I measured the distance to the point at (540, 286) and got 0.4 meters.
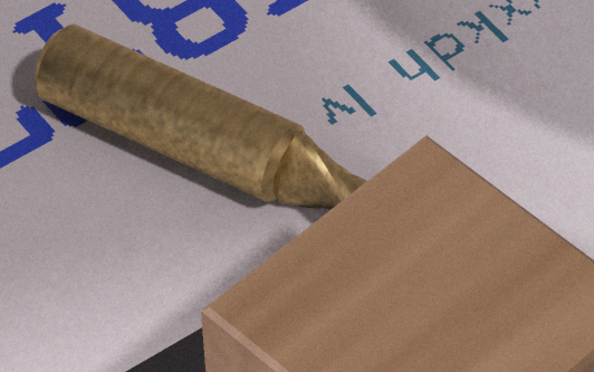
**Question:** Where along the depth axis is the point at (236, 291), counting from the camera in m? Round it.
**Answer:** 0.4 meters.

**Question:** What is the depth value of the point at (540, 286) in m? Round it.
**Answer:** It's 0.4 meters, as stated.

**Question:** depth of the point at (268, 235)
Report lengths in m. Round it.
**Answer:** 0.45 meters.

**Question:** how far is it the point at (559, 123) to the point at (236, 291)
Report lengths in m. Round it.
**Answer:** I get 0.07 meters.

